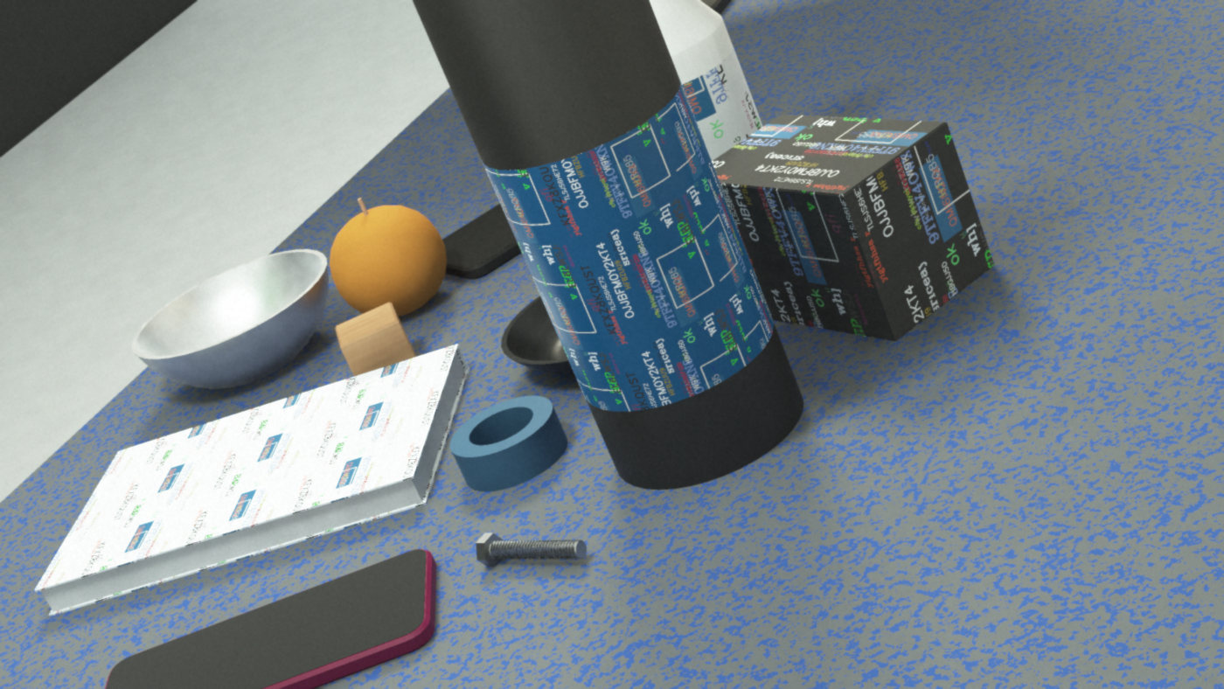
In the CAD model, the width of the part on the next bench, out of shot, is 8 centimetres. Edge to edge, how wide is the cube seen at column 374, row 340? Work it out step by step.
Distance from the camera ≈ 108.2 cm
Edges: (345, 355), (403, 329)
Apparent size = √((403 − 345)² + (355 − 329)²) = 64 px
Focal length ≈ 2070 px
Real size = distance from the camera × apparent size ÷ focal length = 108.2 × 64 ÷ 2070 = 3.3 cm
